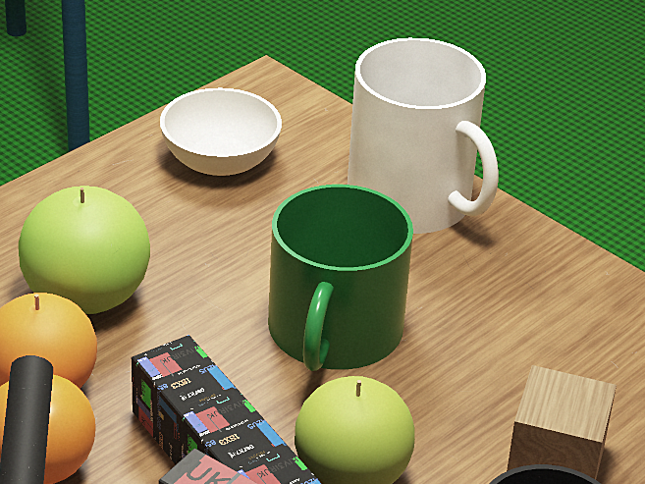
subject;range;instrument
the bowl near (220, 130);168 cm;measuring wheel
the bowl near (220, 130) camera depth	168 cm
